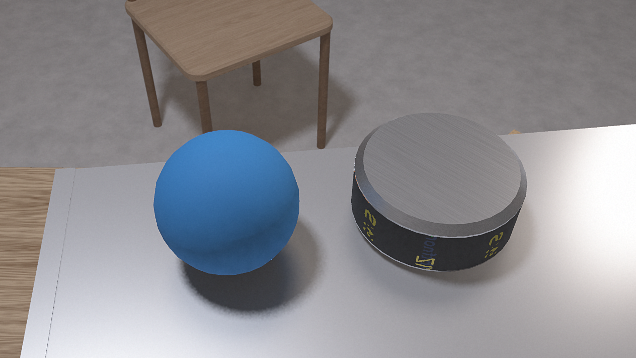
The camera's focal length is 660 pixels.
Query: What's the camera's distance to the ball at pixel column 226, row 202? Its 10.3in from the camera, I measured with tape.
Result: 10.3in
